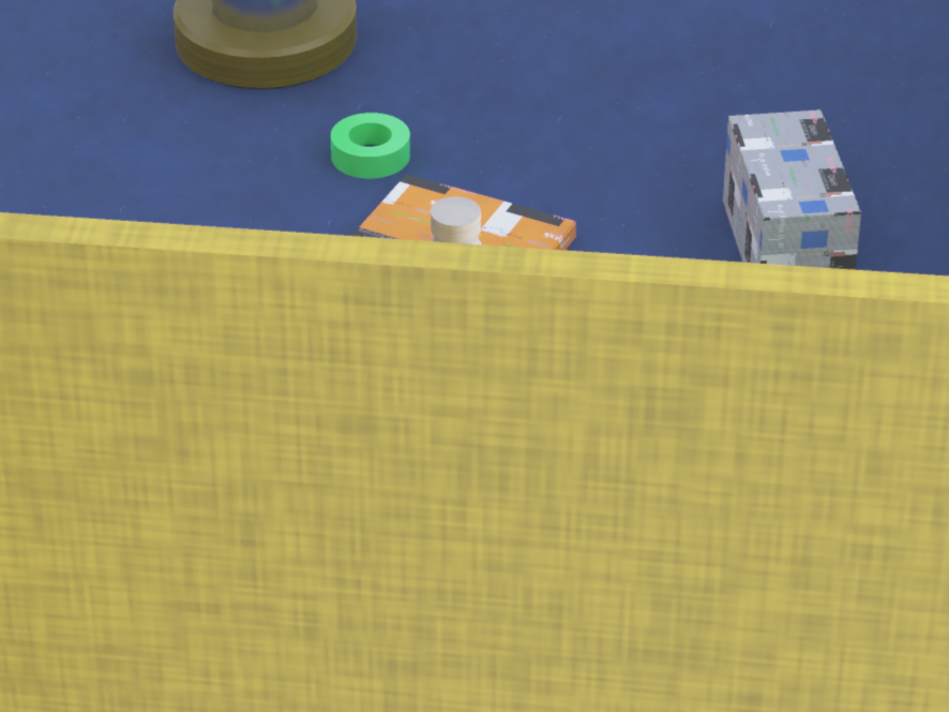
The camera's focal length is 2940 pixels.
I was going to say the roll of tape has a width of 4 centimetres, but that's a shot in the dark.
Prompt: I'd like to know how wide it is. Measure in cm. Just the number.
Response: 6

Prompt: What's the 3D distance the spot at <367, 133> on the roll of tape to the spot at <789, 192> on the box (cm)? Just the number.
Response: 34

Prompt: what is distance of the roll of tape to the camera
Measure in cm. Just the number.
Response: 217

